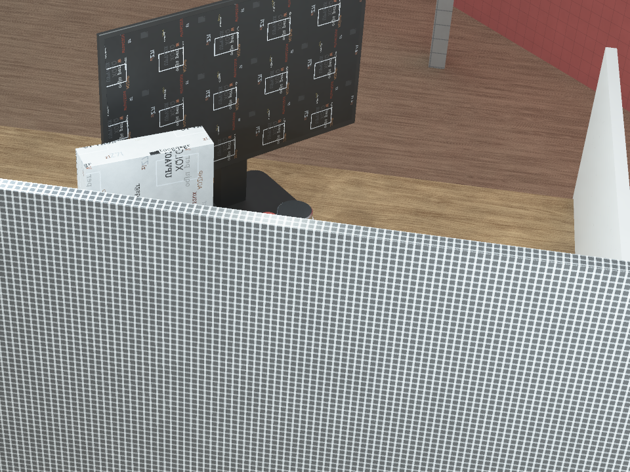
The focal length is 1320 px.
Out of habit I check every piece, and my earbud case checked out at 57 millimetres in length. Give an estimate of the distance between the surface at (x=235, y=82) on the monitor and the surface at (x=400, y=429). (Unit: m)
Approximately 0.83 metres.

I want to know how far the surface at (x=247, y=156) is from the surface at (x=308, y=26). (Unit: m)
Approximately 0.26 metres.

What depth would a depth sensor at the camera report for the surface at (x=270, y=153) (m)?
Approximately 4.26 metres.

